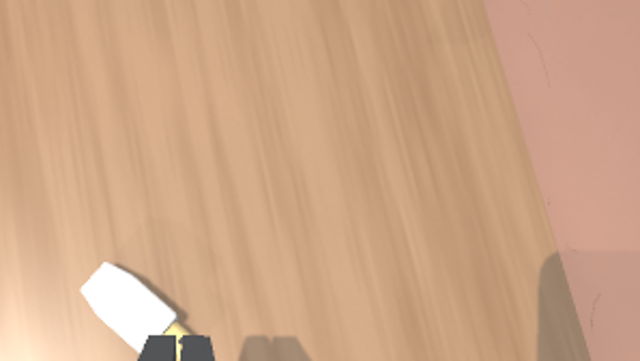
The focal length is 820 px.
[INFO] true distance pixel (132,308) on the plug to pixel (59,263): 0.8 inches
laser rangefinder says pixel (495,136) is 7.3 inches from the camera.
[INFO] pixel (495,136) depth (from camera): 7.3 inches
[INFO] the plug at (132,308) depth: 6.3 inches
